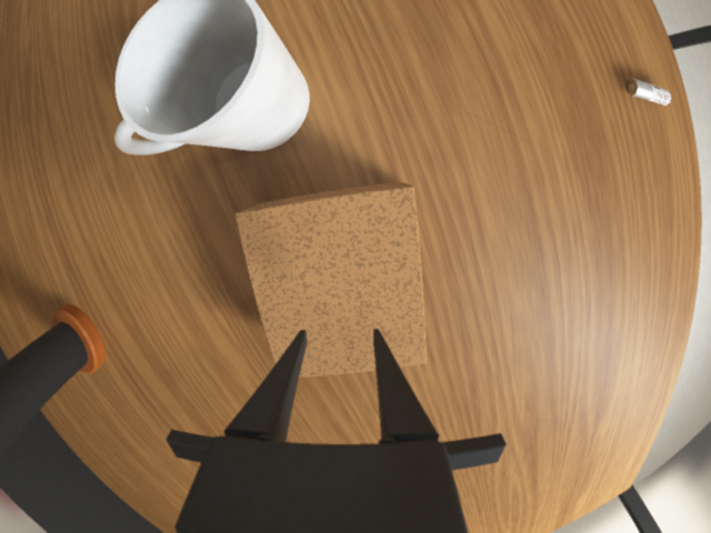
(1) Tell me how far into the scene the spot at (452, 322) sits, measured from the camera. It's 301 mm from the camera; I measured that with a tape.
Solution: 301 mm
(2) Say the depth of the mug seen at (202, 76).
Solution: 191 mm
